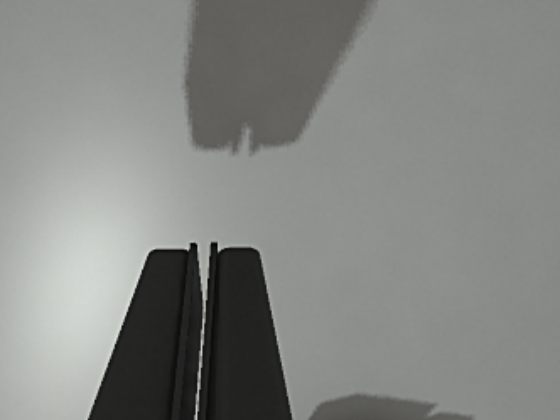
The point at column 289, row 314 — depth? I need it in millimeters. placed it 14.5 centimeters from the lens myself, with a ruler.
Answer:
145 mm.
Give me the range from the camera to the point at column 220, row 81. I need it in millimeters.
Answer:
103 mm.
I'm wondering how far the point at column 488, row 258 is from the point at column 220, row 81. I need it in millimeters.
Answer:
65 mm.
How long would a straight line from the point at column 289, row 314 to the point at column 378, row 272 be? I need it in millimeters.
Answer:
21 mm.
